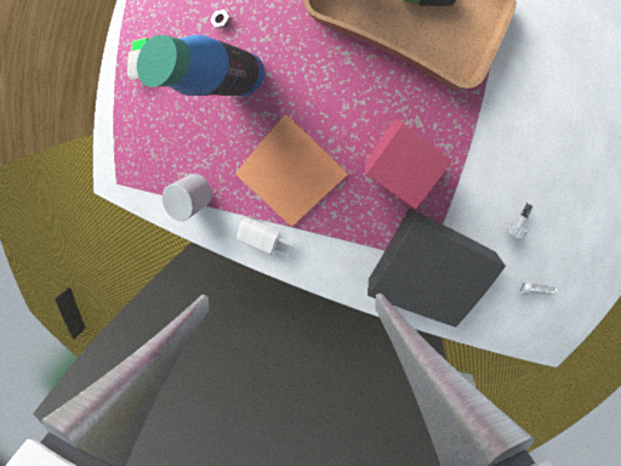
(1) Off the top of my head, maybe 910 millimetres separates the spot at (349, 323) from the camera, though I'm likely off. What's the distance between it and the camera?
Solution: 714 millimetres or so.
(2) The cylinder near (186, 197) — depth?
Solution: I'd say 233 millimetres.
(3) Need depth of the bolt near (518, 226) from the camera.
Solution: 208 millimetres from the camera.
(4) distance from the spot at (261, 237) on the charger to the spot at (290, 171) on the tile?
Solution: They're about 72 millimetres apart.
